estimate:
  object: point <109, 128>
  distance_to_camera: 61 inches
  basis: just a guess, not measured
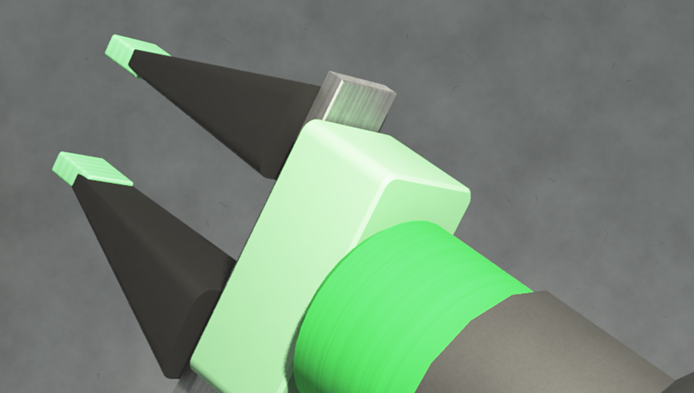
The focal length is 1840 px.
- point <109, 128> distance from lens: 66 inches
